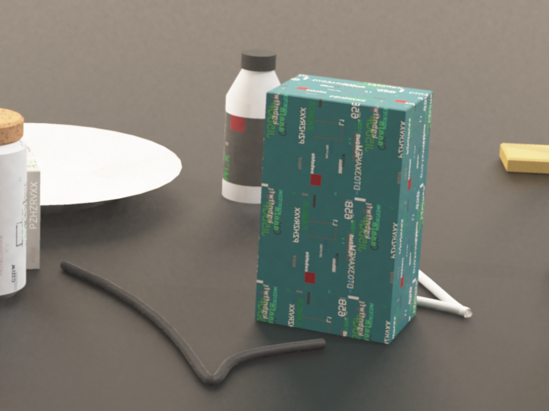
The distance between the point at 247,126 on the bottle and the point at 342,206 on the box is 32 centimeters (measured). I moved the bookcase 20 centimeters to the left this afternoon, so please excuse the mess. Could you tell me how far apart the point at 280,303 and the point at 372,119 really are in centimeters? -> ~15.1 cm.
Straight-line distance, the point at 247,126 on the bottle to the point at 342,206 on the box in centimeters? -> 32 cm.
